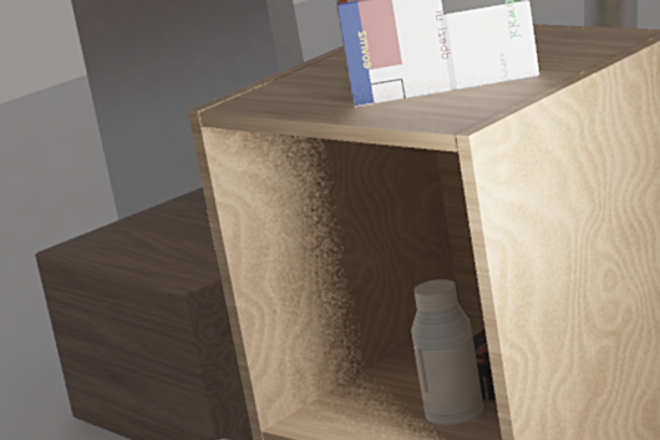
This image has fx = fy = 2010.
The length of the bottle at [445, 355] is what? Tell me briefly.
close to 11 cm
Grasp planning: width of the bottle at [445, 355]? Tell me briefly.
Looks like 4 cm.
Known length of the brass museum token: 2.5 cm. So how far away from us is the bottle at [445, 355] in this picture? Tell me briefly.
I'd say 145 cm.
